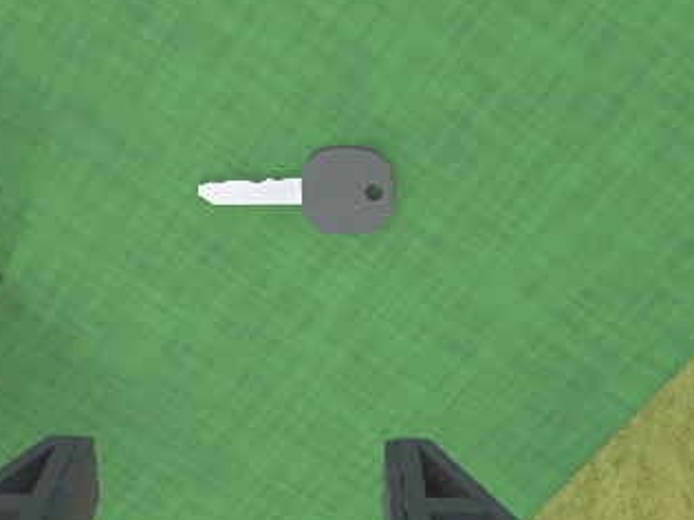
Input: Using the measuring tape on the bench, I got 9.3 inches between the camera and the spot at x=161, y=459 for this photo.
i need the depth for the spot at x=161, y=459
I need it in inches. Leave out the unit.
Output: 9.3
